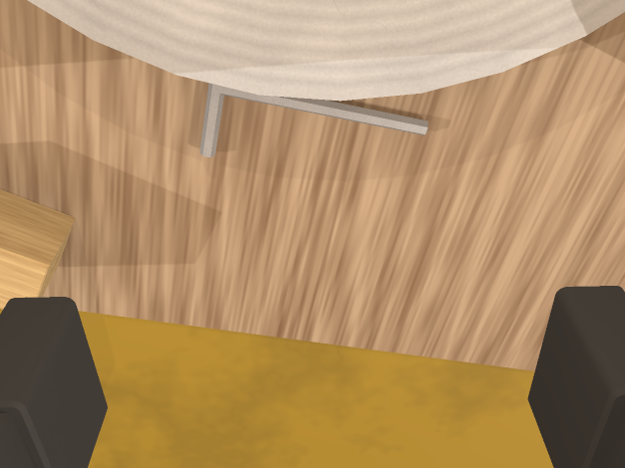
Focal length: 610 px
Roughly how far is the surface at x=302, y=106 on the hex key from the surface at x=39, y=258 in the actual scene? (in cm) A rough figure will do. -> 9
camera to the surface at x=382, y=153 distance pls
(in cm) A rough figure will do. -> 19
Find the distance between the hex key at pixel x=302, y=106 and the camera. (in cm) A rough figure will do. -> 18
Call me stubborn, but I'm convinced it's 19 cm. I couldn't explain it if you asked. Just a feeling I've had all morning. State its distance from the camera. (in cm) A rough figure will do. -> 18
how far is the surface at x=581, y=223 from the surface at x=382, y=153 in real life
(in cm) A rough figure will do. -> 8
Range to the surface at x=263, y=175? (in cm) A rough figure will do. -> 20
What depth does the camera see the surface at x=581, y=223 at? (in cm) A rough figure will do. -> 21
